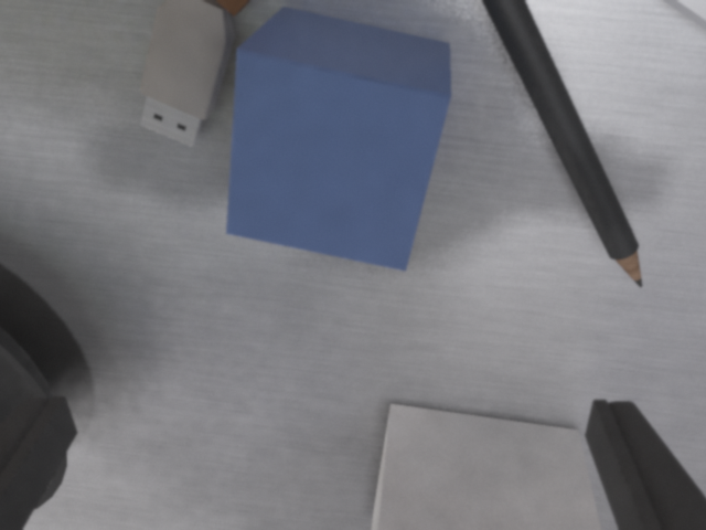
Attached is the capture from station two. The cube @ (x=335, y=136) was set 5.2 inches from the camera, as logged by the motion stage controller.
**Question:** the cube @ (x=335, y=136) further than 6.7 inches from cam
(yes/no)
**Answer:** No

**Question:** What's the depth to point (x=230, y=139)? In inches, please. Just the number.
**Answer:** 7.2

